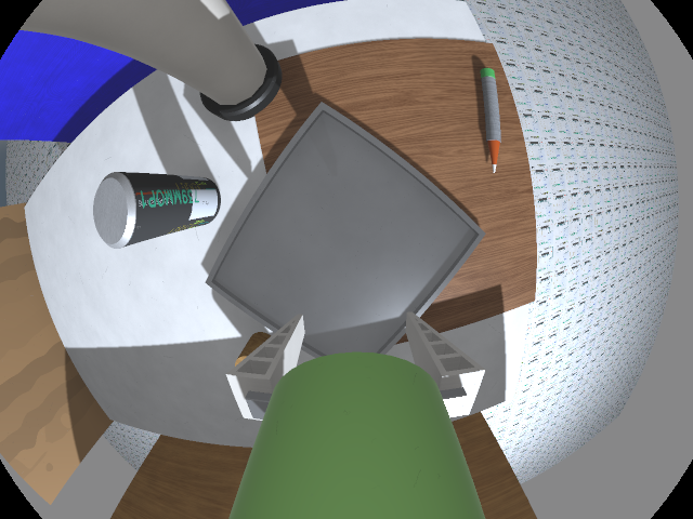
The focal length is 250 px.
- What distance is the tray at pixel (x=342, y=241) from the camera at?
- 24.7 centimetres.
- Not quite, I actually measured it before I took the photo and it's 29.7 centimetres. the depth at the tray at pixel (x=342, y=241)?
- 29.7 centimetres.
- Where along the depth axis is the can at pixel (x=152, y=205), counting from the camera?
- 15.7 centimetres.
